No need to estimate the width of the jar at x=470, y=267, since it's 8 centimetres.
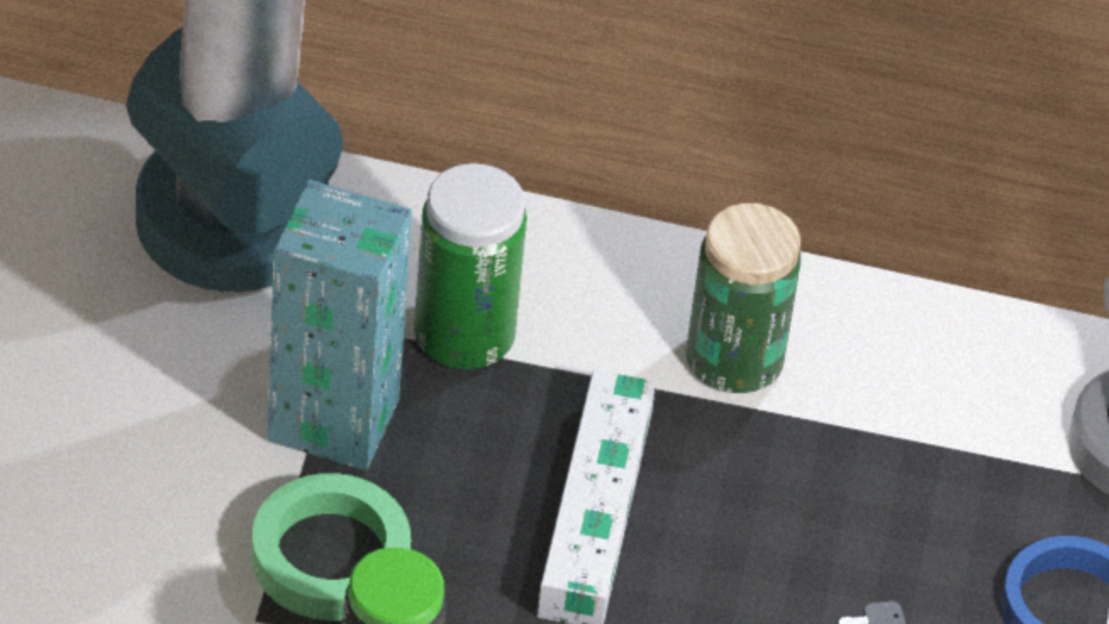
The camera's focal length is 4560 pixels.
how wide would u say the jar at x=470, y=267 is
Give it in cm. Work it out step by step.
True span ≈ 8.0 cm, as given
Answer: 8.0 cm
